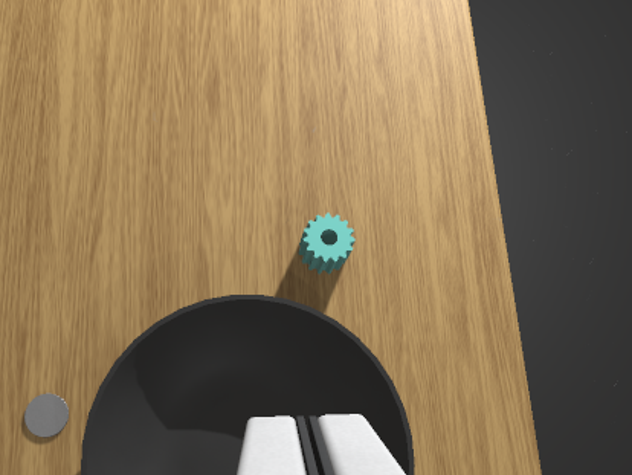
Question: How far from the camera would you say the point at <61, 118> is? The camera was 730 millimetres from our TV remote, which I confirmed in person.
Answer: Its depth is about 434 millimetres.

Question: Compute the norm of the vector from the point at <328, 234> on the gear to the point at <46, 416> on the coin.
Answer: Just about 198 millimetres.

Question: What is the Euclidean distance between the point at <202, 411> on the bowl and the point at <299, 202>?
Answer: Around 148 millimetres, point to point.

